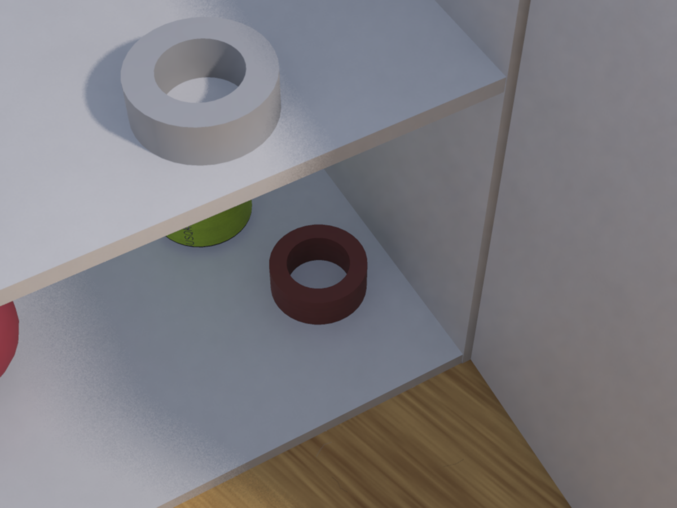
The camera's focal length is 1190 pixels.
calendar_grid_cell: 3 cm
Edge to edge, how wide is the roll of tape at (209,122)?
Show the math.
Distance: about 40.6 cm
Opposite edges: (124, 97), (279, 85)
Size in pixels = sqrt((279 - 124)^2 + (97 - 85)^2) = 155 px
Real size = distance * size in pixels / focal length = 40.6 * 155 / 1190 = 5.3 cm
